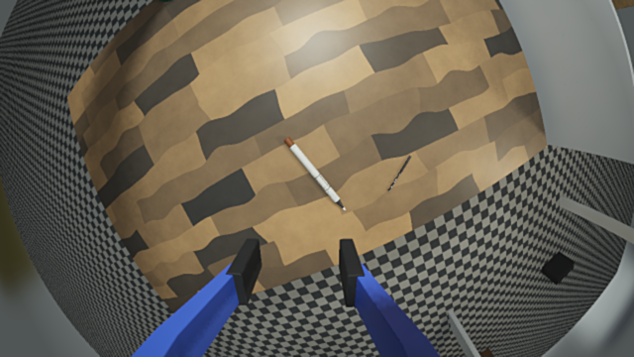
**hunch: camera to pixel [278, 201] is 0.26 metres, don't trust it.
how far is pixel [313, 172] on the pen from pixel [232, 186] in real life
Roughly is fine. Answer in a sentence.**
The 3D distance between pixel [313, 172] on the pen and pixel [232, 186] comes to 0.13 metres.

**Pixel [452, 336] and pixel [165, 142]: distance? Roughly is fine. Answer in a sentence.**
A string stretched from pixel [452, 336] to pixel [165, 142] would measure 2.12 metres.

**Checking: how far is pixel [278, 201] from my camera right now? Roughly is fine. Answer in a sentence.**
In camera coordinates, pixel [278, 201] has a depth of 0.36 metres.

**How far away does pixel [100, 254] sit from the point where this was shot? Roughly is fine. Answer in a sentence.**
In camera coordinates, pixel [100, 254] has a depth of 1.2 metres.

